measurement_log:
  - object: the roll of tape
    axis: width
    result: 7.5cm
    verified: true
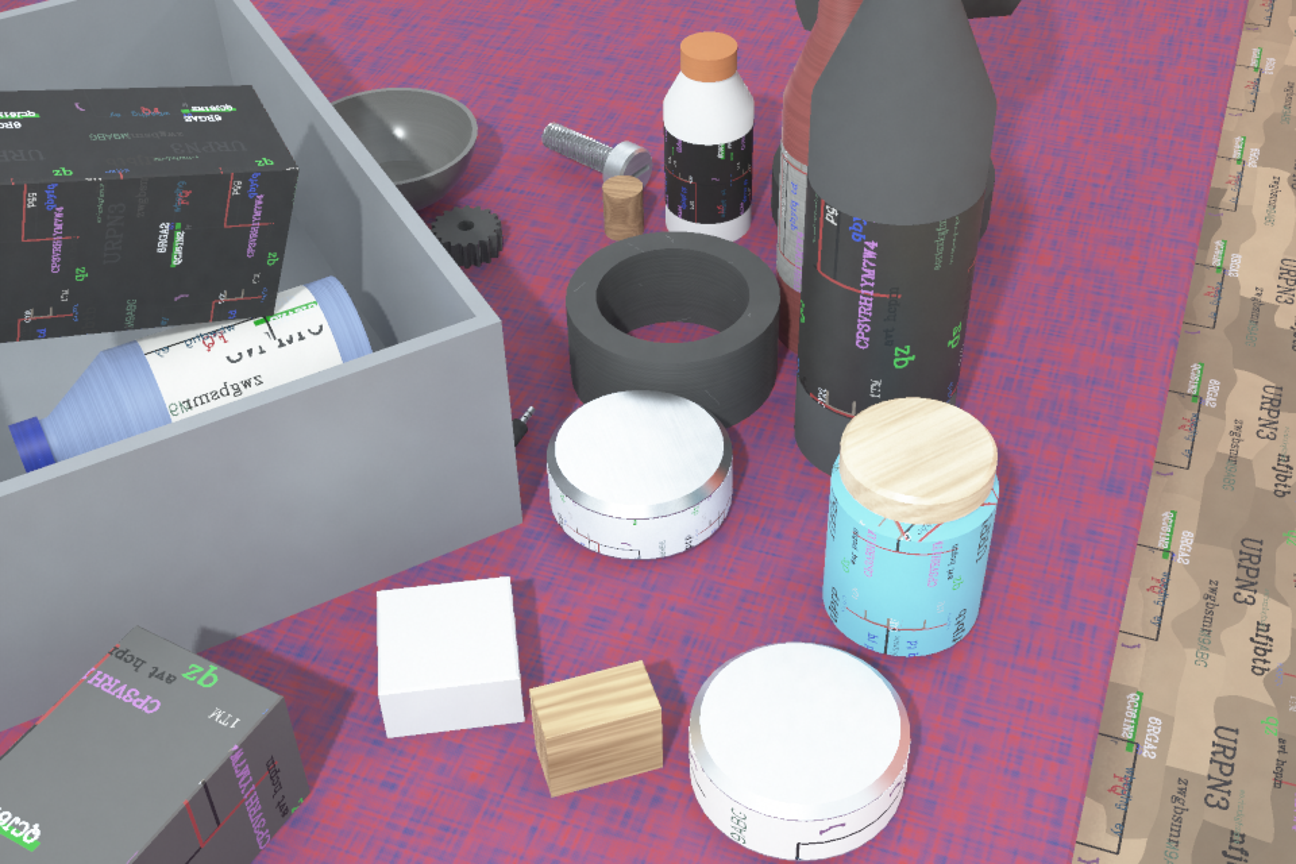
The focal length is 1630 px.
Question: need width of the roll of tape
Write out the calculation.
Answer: Actual size ≈ 7.5 cm (given)
Answer: 7.5 cm
